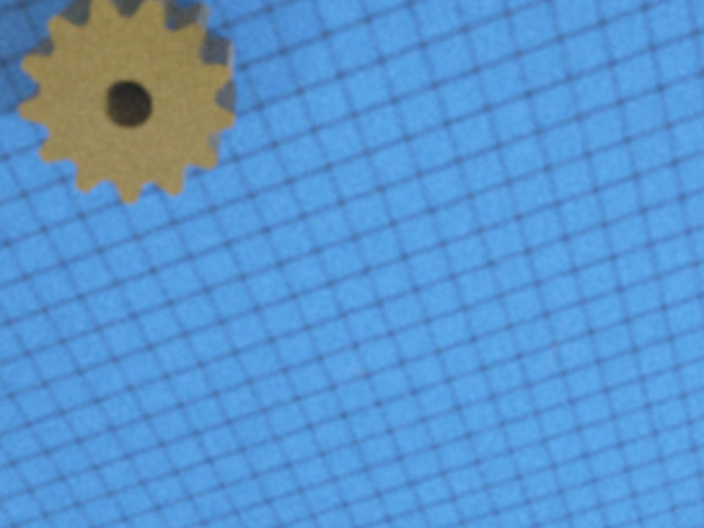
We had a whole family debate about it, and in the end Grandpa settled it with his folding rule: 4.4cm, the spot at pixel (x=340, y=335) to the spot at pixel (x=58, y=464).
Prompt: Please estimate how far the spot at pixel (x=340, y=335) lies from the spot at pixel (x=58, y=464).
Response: 4.4cm

